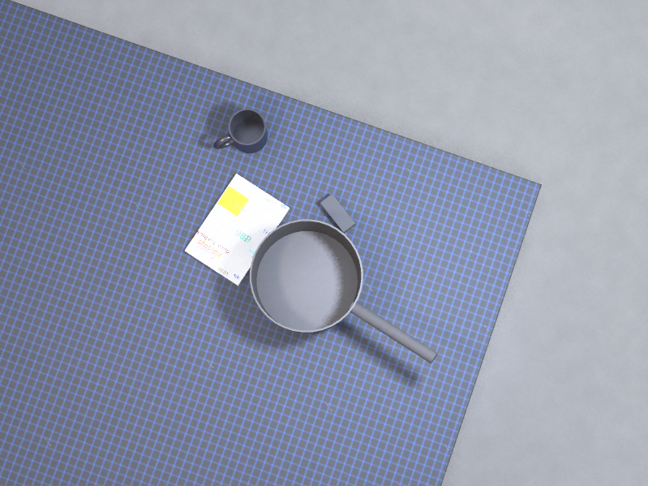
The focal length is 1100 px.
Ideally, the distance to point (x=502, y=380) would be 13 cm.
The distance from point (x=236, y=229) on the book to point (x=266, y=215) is 6 cm.
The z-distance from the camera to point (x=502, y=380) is 276 cm.
